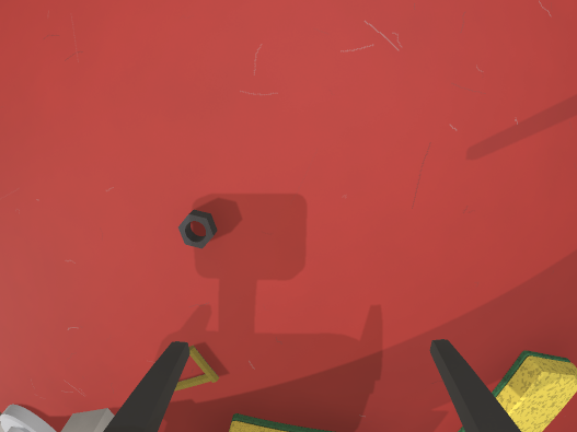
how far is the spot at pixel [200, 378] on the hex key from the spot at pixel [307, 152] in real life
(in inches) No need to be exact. 6
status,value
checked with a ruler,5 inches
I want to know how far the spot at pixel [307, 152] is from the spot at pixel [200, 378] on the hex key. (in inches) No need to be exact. 5
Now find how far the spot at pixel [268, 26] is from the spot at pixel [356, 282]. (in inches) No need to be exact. 4
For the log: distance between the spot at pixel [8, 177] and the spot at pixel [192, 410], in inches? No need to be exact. 7
